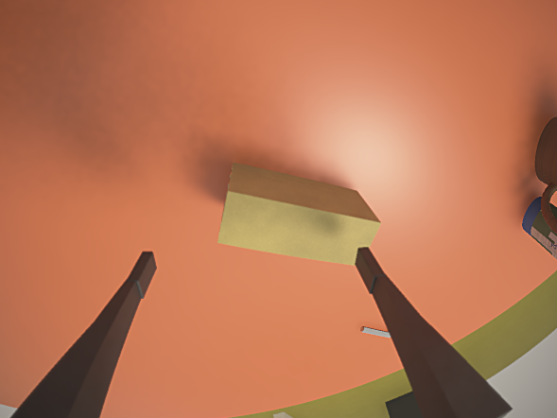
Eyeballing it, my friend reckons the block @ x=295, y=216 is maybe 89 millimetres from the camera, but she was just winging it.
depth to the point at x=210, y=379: 296 millimetres.
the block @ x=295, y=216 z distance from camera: 144 millimetres.
